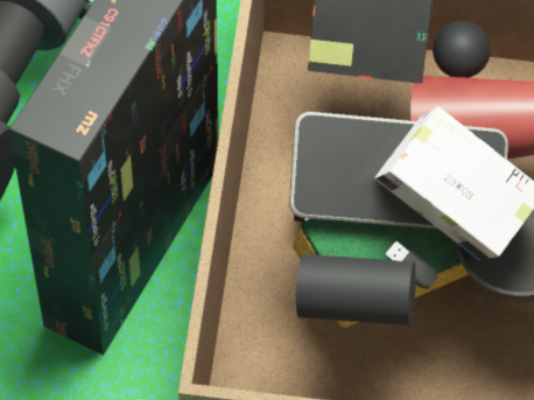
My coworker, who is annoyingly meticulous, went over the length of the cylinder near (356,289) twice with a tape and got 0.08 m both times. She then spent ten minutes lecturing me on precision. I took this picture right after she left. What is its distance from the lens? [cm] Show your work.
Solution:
Real size: about 8.0 cm (your figure)
Opposite edges: (296, 285), (414, 293)
Size in the image = sqrt((414 - 296)^2 + (293 - 285)^2) = 118 px
Focal length: about 2190 px
Distance = focal length * real size / size in the image = 2190 * 8.0 / 118 = 148.5 cm
